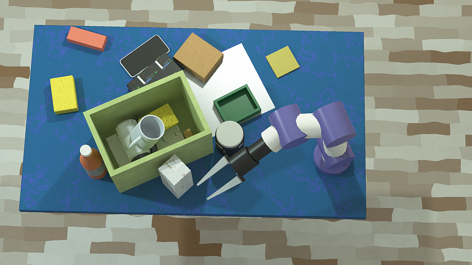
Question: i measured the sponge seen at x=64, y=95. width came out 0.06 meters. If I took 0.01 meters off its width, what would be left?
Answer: 0.05 meters

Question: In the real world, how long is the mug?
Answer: 0.09 meters

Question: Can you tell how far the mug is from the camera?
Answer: 2.28 meters

